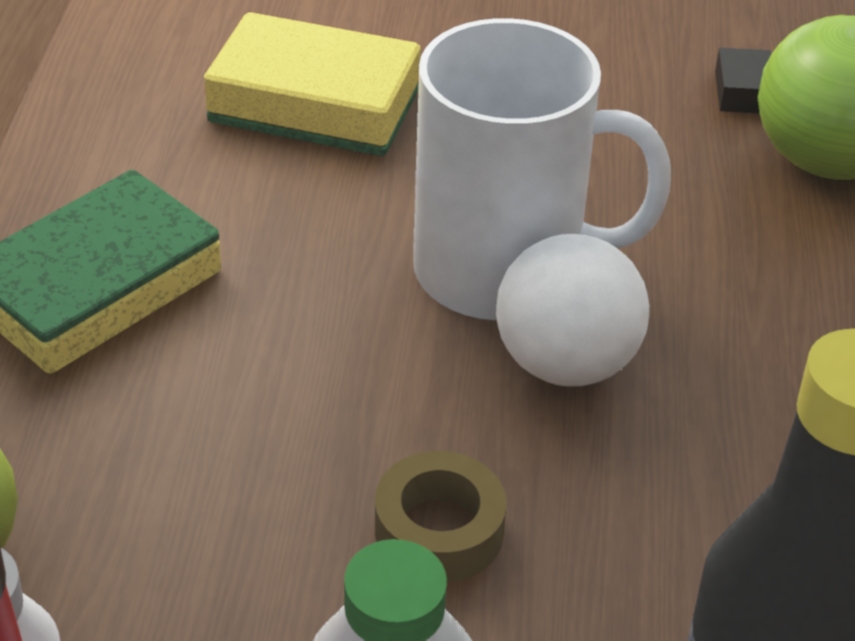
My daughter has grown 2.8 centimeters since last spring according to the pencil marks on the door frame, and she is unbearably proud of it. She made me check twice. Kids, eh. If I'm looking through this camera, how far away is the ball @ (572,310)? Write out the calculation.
Physical size ≈ 6.5 cm
Edge pixels: (504, 276), (640, 343)
Size in the image = √((640 − 504)² + (343 − 276)²) = 152 px
Focal length ≈ 1710 px
Distance = focal length × physical size ÷ size in the image = 1710 × 6.5 ÷ 152 = 73.1 cm
